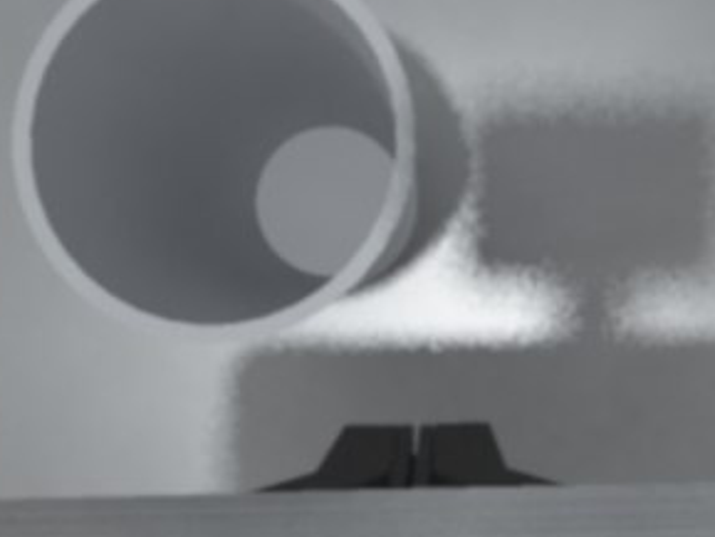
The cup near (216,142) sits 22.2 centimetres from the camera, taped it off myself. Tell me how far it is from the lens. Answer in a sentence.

Measured from the camera, the cup near (216,142) is 22.2 centimetres away.

